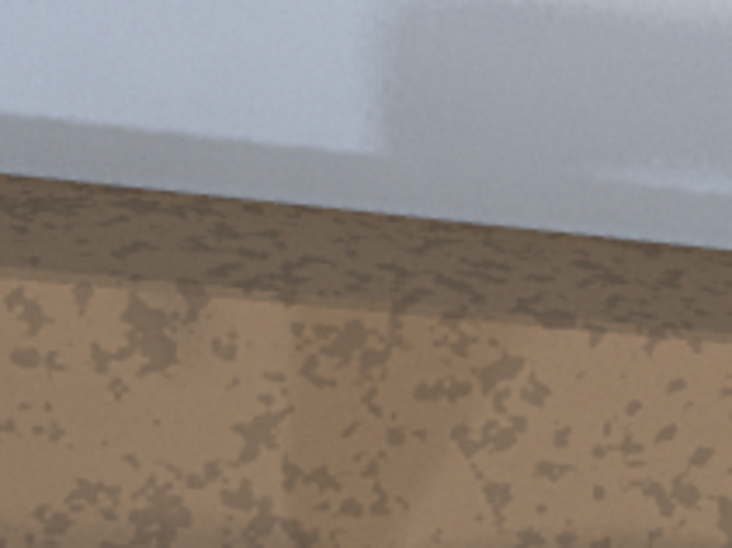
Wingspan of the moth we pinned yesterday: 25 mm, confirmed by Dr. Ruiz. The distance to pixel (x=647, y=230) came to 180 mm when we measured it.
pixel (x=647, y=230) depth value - 180 mm
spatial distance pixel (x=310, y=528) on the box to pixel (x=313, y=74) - 49 mm
